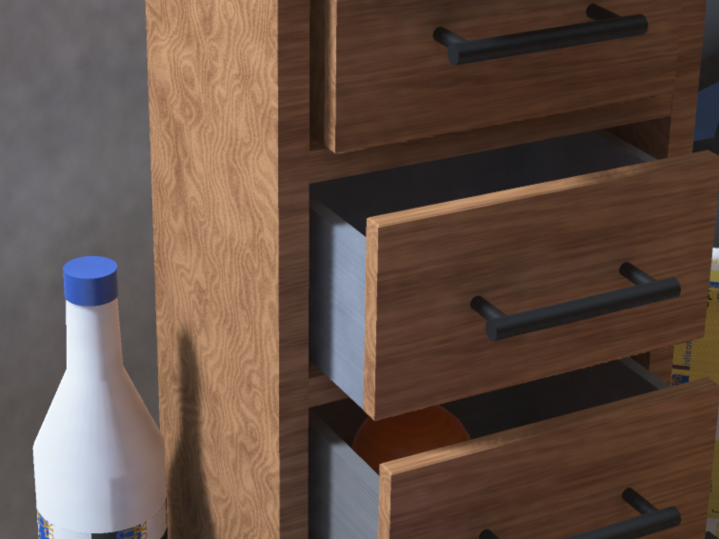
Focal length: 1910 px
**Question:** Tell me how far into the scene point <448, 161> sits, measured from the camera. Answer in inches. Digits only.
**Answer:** 44.9

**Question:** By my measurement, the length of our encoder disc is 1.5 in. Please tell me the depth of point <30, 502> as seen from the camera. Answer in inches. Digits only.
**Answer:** 63.2

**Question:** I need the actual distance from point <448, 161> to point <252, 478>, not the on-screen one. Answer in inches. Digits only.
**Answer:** 9

